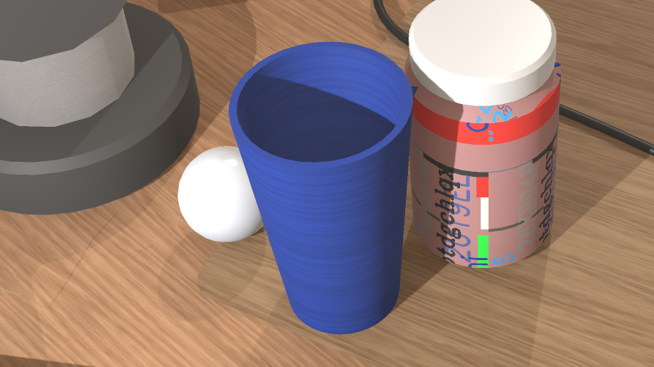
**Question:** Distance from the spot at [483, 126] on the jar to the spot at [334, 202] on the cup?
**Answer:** Estimated: 68 mm.

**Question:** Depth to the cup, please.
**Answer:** 470 mm or so.

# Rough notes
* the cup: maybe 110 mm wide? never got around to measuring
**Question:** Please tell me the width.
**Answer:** Probably around 61 mm.

